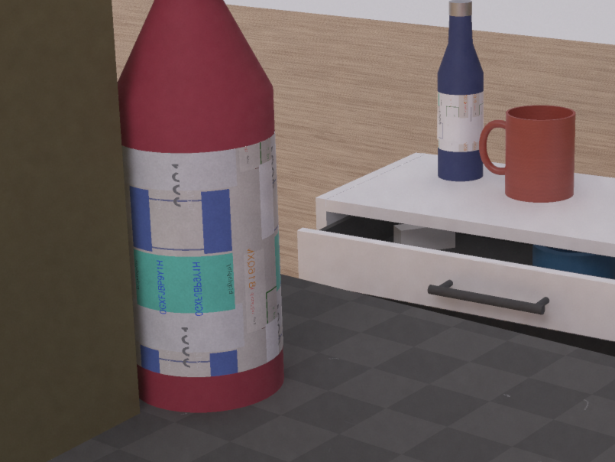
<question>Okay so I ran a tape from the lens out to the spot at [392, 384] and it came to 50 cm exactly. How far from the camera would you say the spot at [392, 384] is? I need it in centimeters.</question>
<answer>50</answer>
